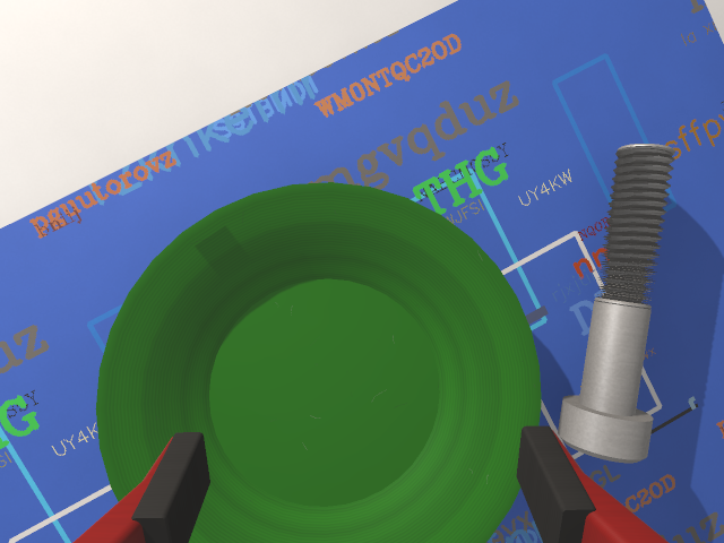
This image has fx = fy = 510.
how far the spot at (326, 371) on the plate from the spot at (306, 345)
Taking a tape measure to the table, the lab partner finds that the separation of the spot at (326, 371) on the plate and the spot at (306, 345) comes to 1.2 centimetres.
1.2 centimetres

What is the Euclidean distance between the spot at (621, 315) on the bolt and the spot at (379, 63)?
12.3 centimetres

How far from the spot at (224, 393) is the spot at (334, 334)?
4.4 centimetres

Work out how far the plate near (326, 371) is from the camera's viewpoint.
18.4 centimetres

